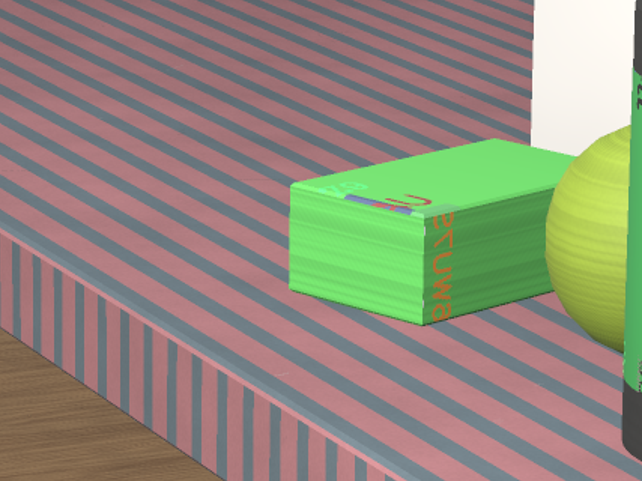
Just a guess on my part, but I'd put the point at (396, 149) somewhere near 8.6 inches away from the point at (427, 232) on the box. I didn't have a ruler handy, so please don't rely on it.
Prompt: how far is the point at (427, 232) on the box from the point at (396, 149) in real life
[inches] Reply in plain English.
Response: 7.6 inches or so.

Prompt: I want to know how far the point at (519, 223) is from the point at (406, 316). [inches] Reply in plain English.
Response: About 1.6 inches.

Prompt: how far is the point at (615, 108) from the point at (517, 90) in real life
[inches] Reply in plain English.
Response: Roughly 7.7 inches in a straight line.

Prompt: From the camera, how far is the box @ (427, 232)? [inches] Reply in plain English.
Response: It's 37.8 inches away.

